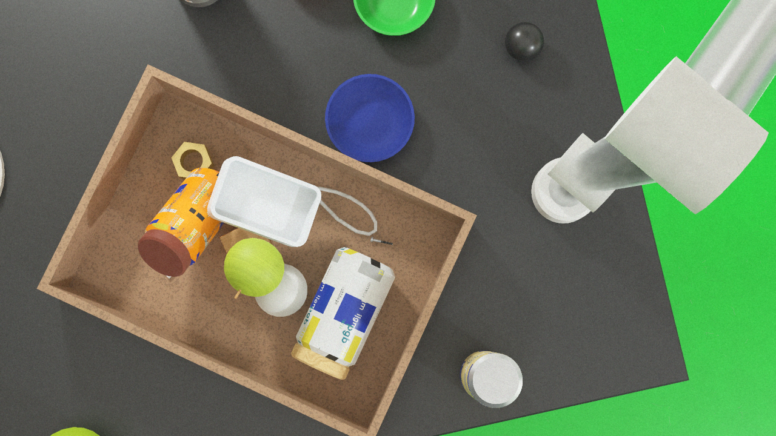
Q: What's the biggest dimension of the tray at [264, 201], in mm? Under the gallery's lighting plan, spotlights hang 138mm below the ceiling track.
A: 110
